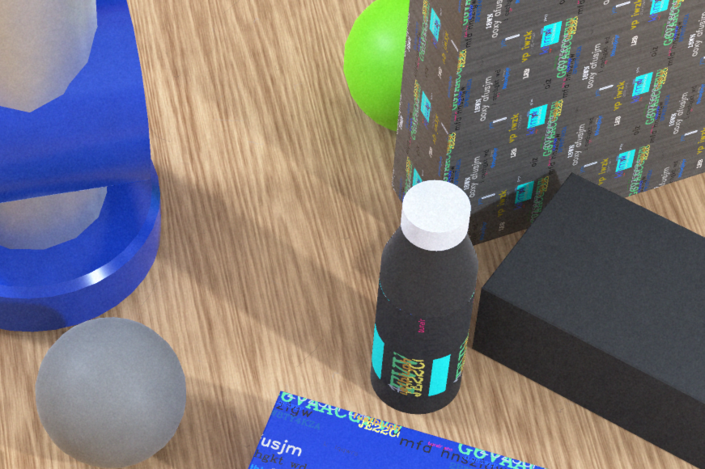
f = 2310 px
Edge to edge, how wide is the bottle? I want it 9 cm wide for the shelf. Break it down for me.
Depth ≈ 105.8 cm
Opposite edges: (378, 291), (473, 302)
Size in pixels = √((473 − 378)² + (302 − 291)²) = 96 px
Physical size = depth × size in pixels / focal length = 105.8 × 96 / 2310 = 4.4 cm
